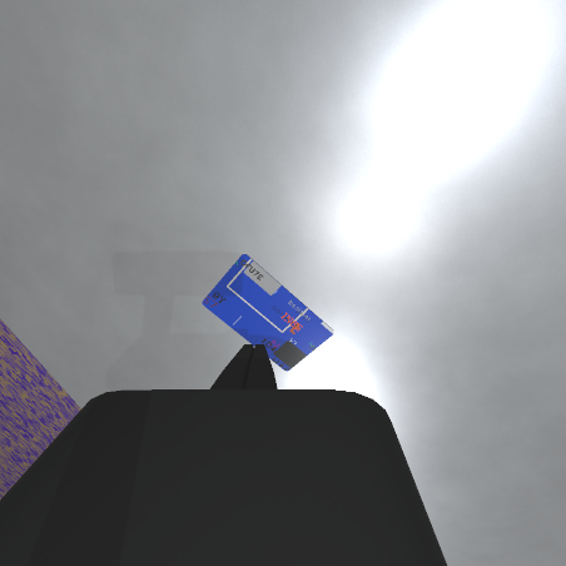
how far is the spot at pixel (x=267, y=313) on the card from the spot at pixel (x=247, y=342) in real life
3.2 cm
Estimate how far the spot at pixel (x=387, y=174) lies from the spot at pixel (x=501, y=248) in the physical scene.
8.1 cm
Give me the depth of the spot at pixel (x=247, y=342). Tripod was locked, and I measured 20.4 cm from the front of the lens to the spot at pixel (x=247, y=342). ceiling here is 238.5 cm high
20.4 cm
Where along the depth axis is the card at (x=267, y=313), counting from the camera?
19 cm
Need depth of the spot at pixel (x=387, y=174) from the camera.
14.4 cm
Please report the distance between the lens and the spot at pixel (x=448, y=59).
12.1 cm
